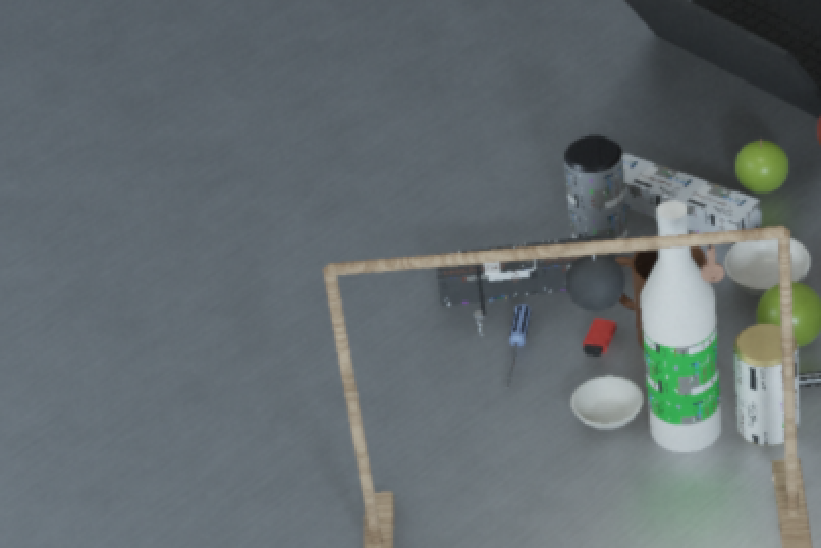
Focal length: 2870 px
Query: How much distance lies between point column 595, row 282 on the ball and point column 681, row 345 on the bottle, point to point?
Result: About 0.26 m, straight-line.
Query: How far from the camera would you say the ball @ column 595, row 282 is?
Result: It's about 2.7 m away.
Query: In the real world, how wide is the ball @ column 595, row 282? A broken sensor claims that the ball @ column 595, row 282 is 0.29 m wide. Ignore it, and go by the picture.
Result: 0.05 m wide.
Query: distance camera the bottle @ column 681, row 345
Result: The bottle @ column 681, row 345 sits about 2.94 m away.
